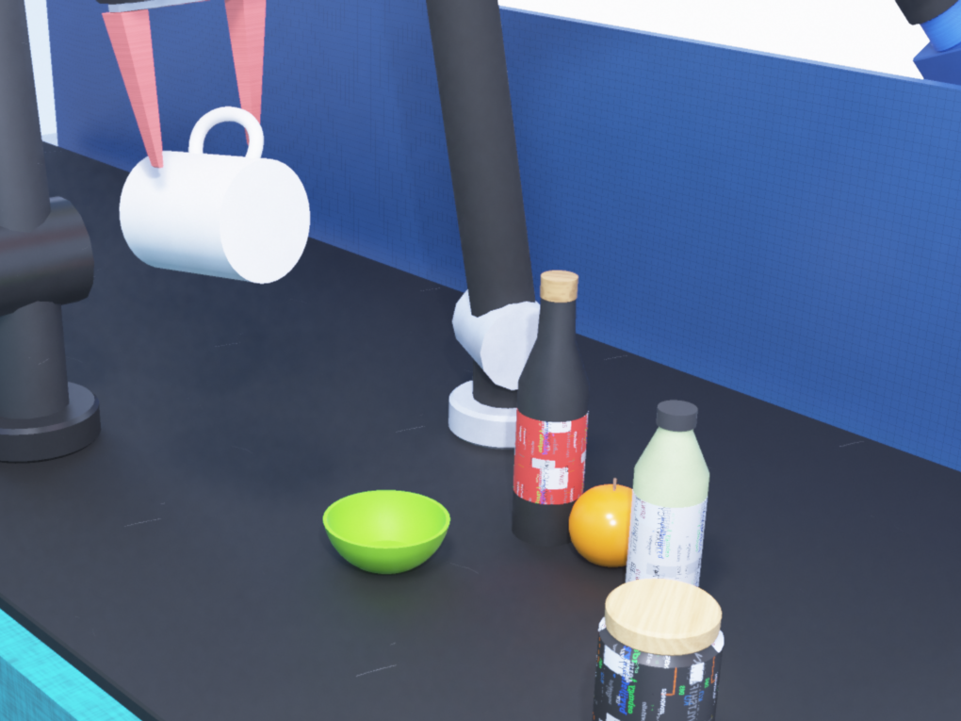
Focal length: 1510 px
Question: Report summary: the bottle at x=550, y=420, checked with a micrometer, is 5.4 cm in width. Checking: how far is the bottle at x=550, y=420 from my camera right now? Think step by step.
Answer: Physical size = 5.4 cm (your figure)
Edges: (516, 406), (588, 410)
Size in pixels = √((588 - 516)² + (410 - 406)²) = 72 px
Distance from the camera = focal length × physical size / size in pixels = 1510 × 5.4 / 72 = 113.3 cm
